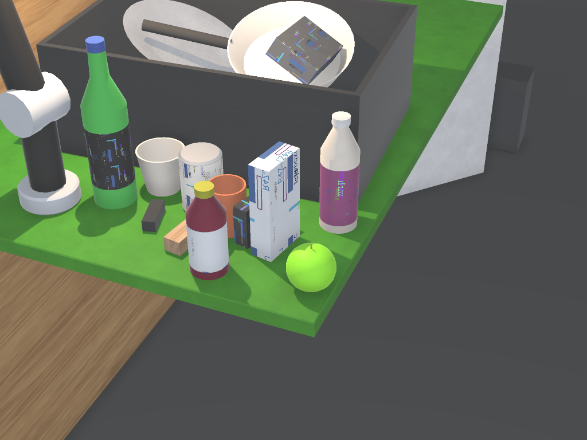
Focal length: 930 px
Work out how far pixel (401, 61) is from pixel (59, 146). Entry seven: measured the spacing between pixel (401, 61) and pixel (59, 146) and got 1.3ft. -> 1.3ft
